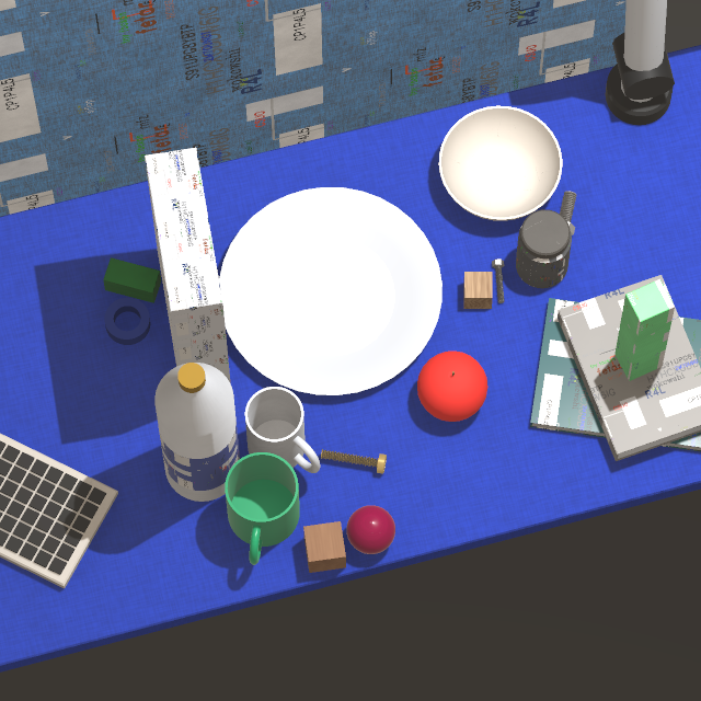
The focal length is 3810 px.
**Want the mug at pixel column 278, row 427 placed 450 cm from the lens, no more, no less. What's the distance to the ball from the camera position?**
Approx. 439 cm.

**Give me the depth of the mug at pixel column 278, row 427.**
Approx. 448 cm.

